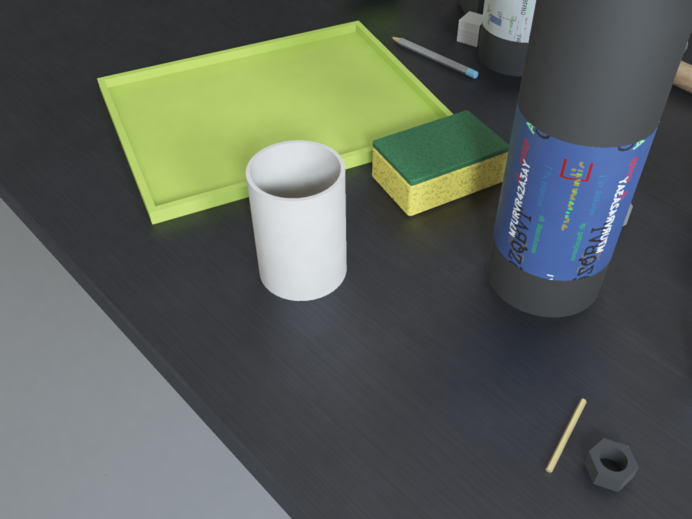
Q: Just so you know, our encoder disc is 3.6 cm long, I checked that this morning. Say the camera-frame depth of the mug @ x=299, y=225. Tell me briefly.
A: About 49.2 cm from the camera.
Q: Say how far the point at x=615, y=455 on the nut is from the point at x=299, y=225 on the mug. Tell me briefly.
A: About 25.3 cm.
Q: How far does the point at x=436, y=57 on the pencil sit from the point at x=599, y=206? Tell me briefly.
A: I get 39.6 cm.
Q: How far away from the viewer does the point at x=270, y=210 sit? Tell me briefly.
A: Roughly 48.8 cm from the viewpoint.
